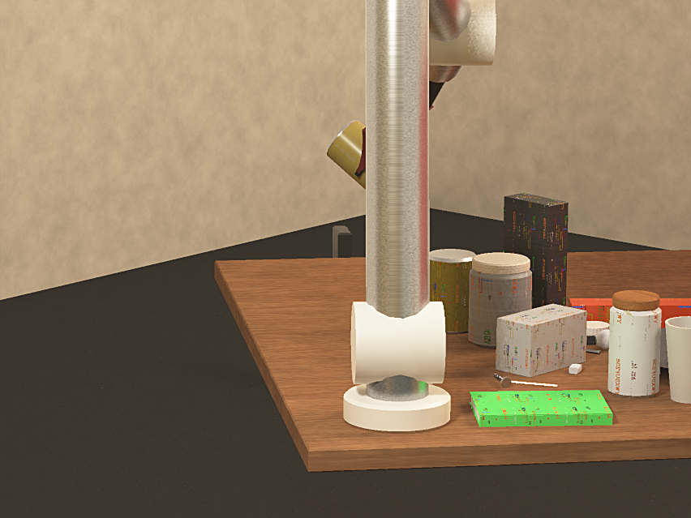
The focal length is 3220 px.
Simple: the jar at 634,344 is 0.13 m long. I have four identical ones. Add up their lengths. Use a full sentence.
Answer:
That would be 0.52 m.
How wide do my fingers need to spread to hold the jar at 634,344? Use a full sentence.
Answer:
Edge to edge, the jar at 634,344 spans 0.06 m.
